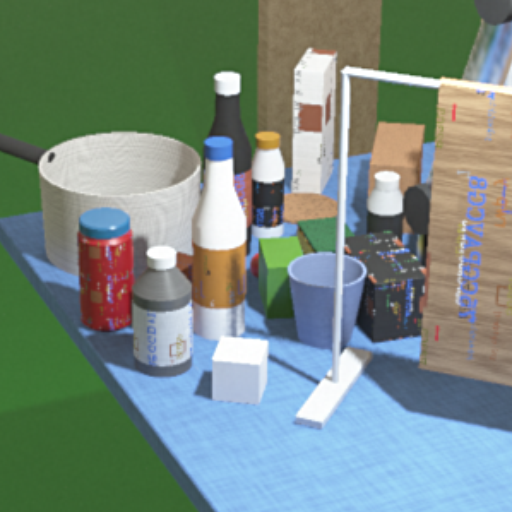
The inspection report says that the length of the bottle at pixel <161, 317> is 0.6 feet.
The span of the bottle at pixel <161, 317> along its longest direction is 0.6 feet.
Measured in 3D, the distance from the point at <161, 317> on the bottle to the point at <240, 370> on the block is 0.4 feet.
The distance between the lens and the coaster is 9.2 feet.
